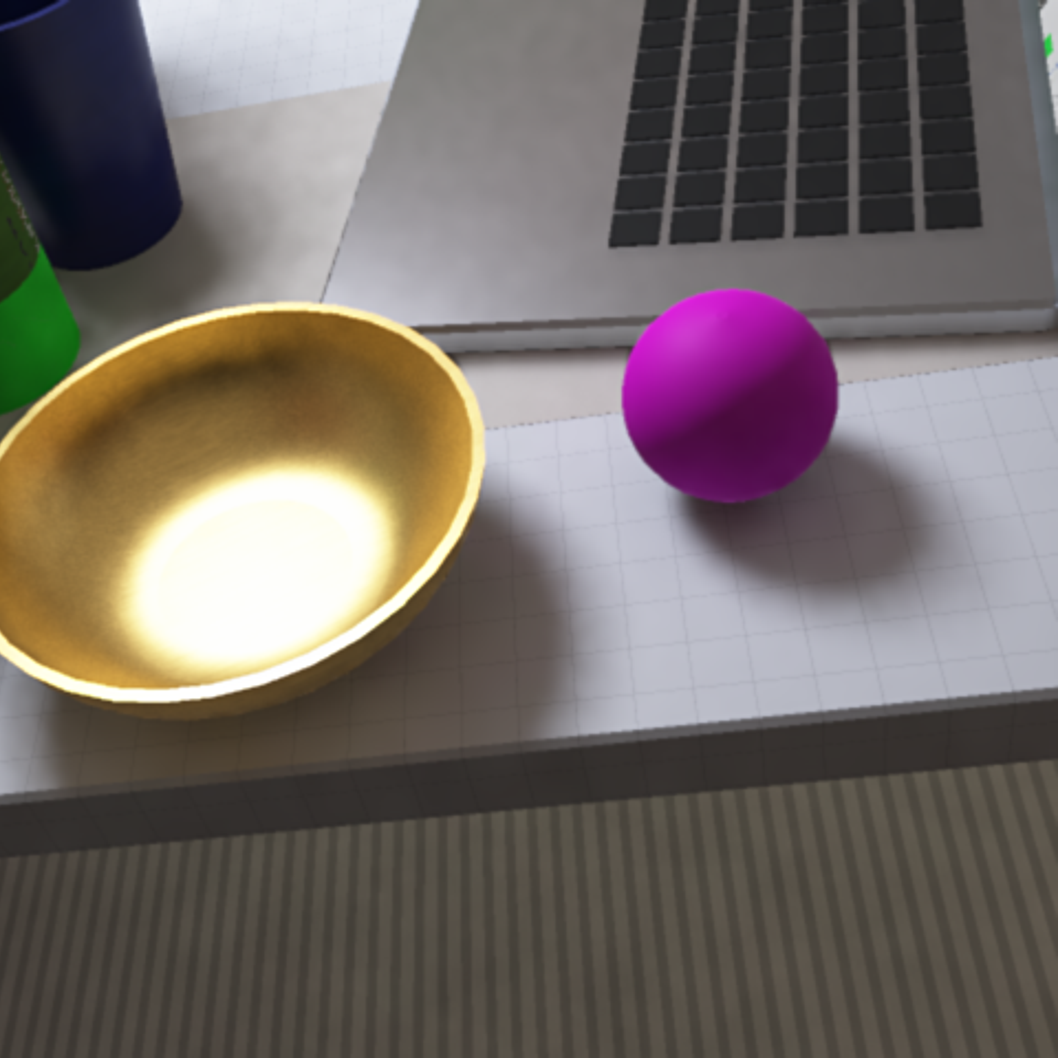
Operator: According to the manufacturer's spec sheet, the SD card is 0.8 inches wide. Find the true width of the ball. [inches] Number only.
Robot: 2.1
